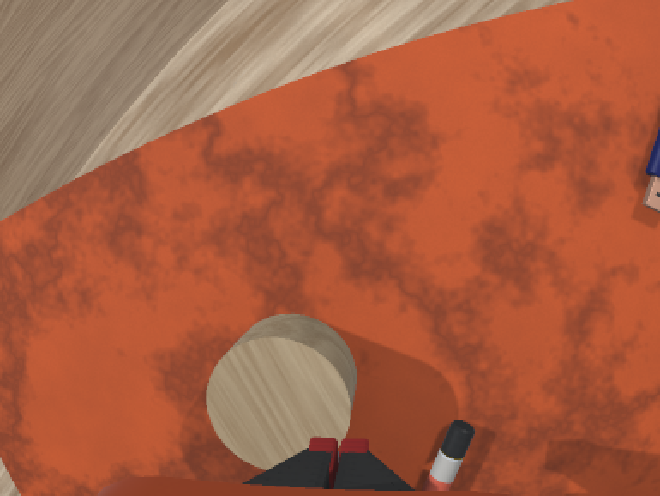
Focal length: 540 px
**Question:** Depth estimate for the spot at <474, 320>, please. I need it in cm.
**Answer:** 19.8 cm

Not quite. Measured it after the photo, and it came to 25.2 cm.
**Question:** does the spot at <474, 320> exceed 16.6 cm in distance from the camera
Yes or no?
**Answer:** Yes

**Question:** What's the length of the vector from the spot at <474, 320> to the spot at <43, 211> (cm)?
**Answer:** 23.5 cm

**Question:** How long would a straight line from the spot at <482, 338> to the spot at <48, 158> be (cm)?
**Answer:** 126.6 cm

